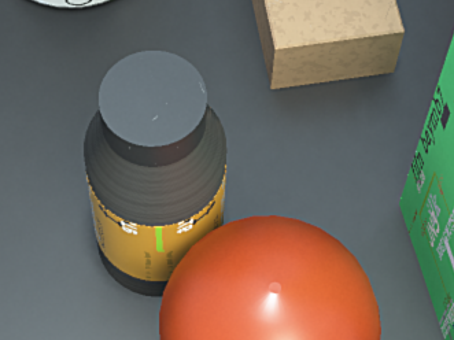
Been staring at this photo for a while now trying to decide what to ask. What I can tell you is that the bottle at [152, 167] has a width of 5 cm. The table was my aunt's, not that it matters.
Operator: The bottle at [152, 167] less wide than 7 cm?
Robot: Yep
